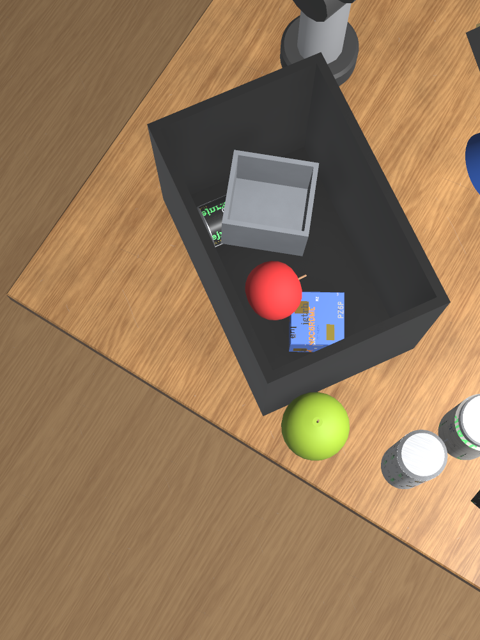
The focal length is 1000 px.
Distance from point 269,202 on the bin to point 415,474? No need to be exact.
14 in
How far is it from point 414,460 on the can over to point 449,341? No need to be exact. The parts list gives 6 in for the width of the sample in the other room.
9 in
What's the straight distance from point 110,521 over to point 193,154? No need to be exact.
44 in
